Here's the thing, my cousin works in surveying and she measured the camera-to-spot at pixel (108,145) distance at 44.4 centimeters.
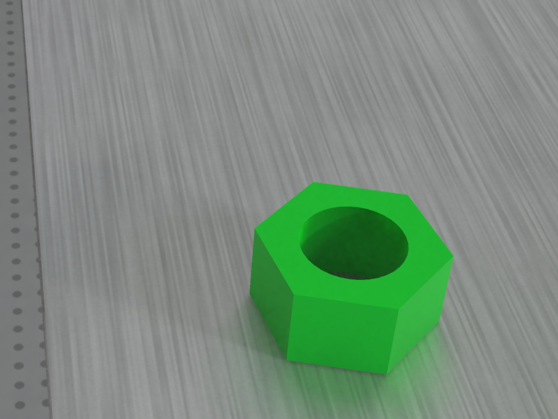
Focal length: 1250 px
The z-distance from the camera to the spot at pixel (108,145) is 44.4 centimeters.
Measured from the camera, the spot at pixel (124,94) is 46.9 centimeters away.
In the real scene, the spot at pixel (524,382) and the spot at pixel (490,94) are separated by 15.1 centimeters, point to point.
